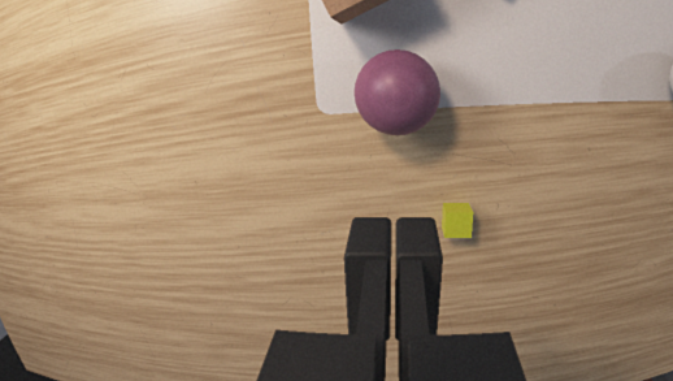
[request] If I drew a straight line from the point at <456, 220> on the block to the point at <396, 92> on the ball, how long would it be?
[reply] 13.1 centimeters
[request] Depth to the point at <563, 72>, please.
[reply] 31.3 centimeters
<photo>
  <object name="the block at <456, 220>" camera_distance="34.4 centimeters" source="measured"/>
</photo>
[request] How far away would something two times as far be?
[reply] 68.8 centimeters
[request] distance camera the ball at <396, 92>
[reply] 27.6 centimeters
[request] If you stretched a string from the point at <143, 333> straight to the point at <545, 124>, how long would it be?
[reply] 51.8 centimeters
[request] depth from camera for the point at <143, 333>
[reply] 47.5 centimeters
